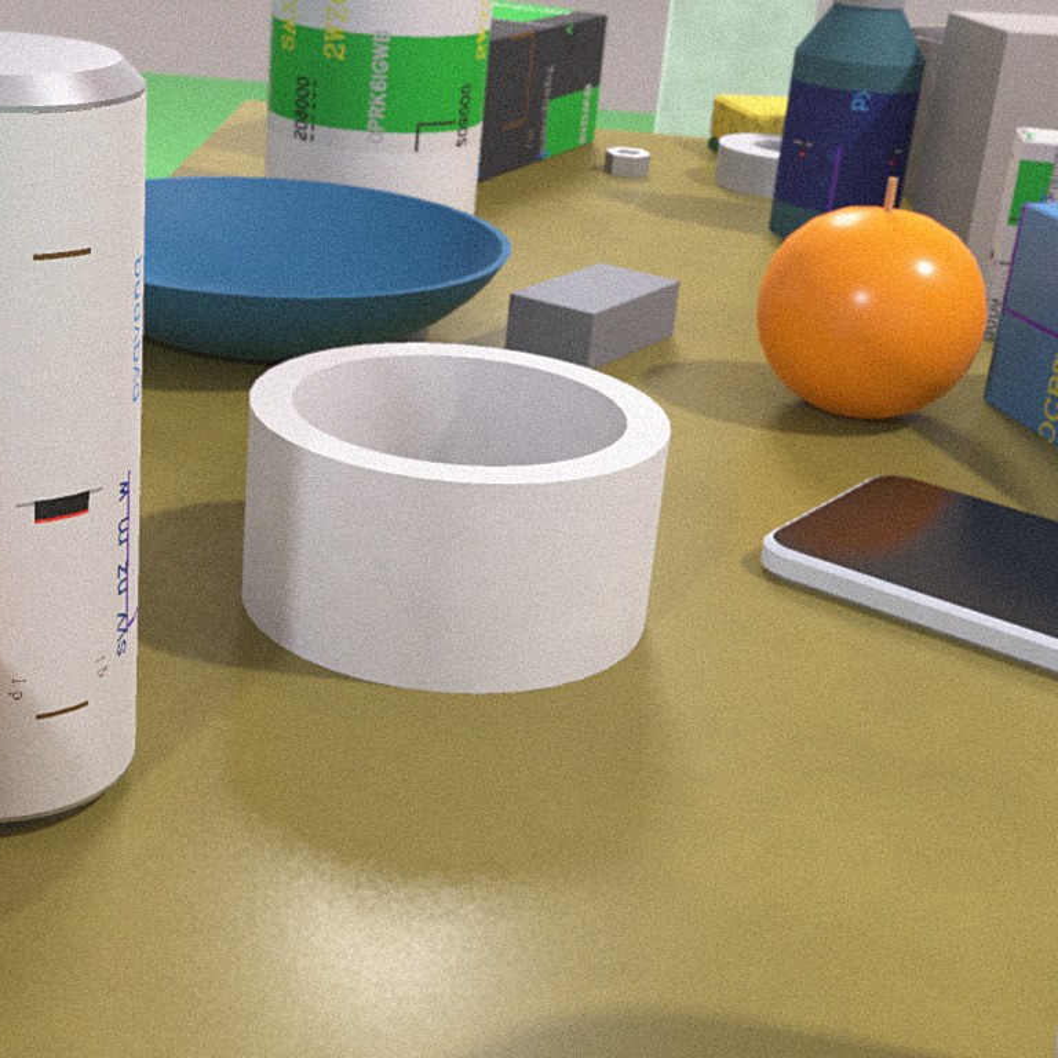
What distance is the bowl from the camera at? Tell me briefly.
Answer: 0.678m, roughly.
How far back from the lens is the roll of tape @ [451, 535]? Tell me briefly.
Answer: The depth is 0.378m.
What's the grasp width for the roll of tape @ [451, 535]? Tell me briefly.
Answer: That'd be about 0.091m.
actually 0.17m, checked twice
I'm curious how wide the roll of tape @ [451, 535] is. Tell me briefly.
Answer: You said it's 0.17m.
